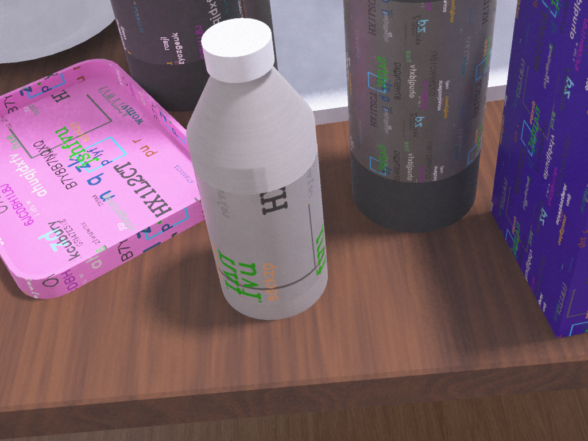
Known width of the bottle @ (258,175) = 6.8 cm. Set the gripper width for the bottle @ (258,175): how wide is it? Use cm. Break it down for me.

Real size ≈ 6.8 cm (as stated)
No estimate is needed, so the answer is 6.8 cm.
